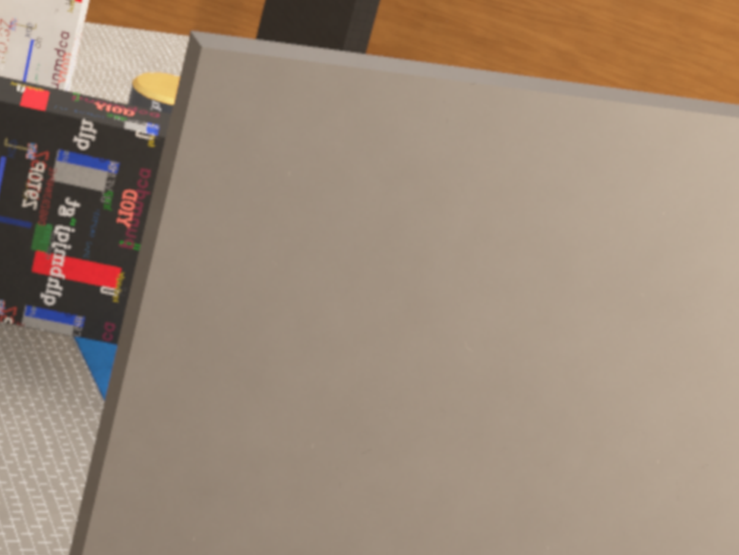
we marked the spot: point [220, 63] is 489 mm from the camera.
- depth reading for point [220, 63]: 489 mm.
